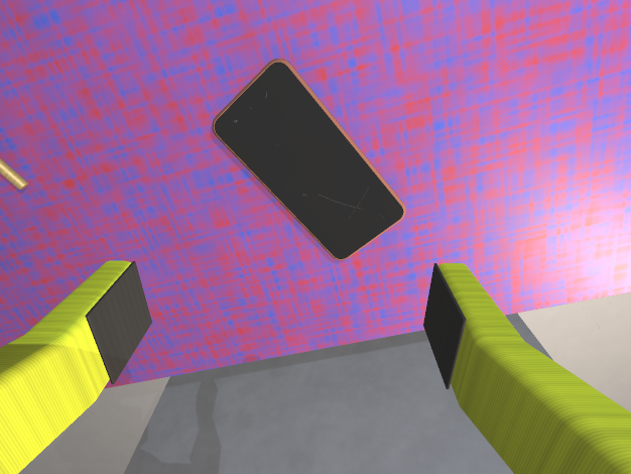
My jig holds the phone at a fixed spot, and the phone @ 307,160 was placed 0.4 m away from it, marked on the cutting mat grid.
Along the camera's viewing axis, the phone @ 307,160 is 0.4 m out.
